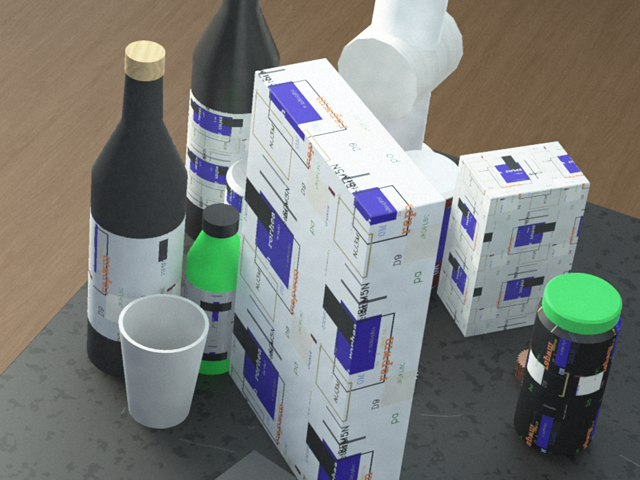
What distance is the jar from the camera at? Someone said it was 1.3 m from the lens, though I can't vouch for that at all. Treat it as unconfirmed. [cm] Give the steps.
Physical span ≈ 15.7 cm
Opposite edges: (548, 453), (588, 274)
Apparent span = sqrt((588 - 548)^2 + (453 - 274)^2) = 183 px
Focal length ≈ 1940 px
Distance = focal length * physical span / apparent span = 1940 * 15.7 / 183 = 166.4 cm
